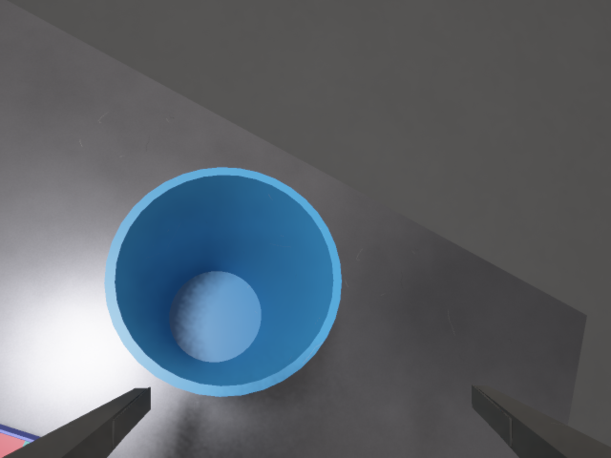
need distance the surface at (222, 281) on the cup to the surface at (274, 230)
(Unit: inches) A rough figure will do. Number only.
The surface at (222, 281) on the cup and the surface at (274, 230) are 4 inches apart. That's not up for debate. 4
